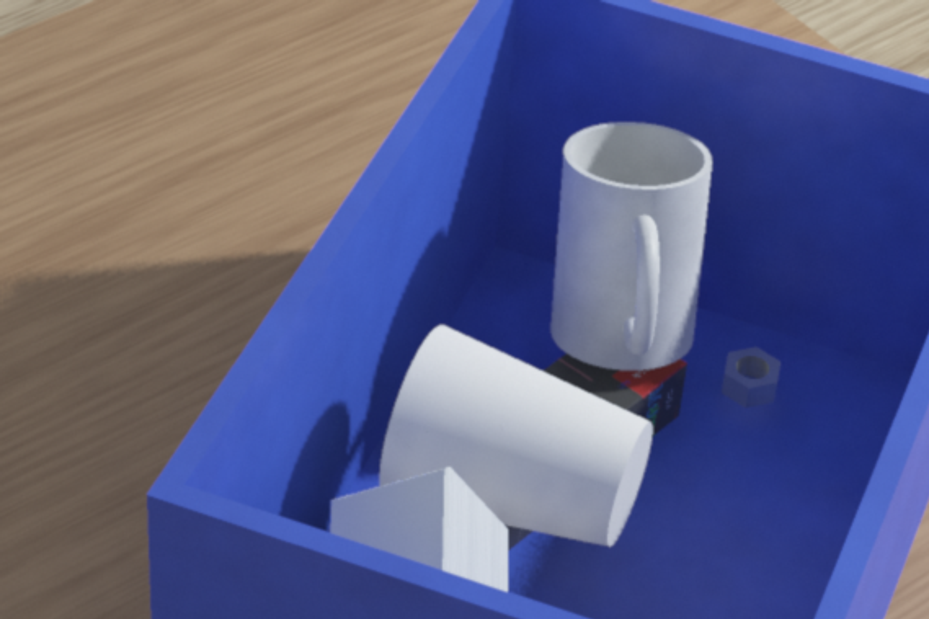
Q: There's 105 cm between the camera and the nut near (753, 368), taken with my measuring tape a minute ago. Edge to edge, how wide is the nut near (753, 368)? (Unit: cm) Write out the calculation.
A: Distance = 105.0 cm (given)
Edge pixels: (726, 373), (776, 382)
Span in pixels = sqrt((776 - 726)^2 + (382 - 373)^2) = 51 px
Focal length ≈ 2770 px
True span = distance * span in pixels / focal length = 105.0 * 51 / 2770 = 1.9 cm
